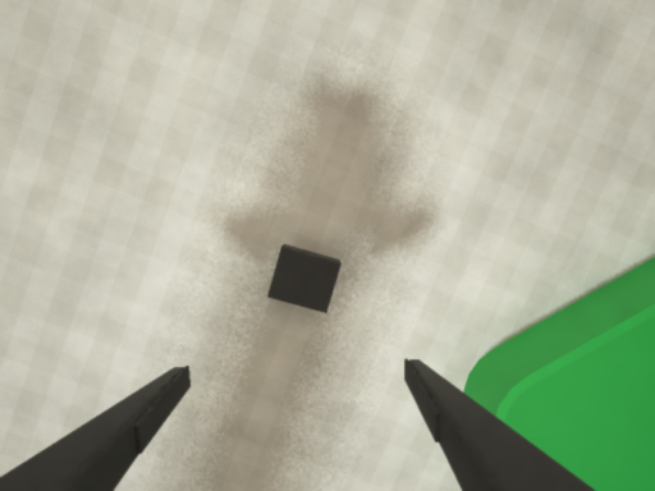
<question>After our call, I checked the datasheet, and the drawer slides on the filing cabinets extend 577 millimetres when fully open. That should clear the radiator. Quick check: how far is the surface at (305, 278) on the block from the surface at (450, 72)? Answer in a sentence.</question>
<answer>It's about 184 millimetres.</answer>
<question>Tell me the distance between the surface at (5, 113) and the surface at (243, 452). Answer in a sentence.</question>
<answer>That's roughly 306 millimetres.</answer>
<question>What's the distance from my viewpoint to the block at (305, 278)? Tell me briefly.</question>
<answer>215 millimetres.</answer>
